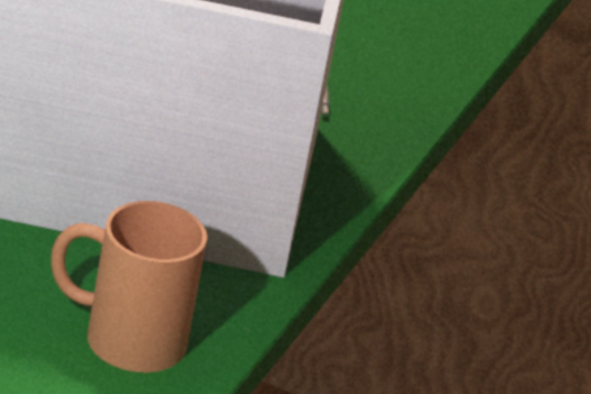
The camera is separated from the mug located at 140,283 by 3.48 m.
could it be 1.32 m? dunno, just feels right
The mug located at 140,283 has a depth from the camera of 3.48 m.
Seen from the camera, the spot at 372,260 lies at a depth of 4.73 m.
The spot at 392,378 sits 4.79 m from the camera.
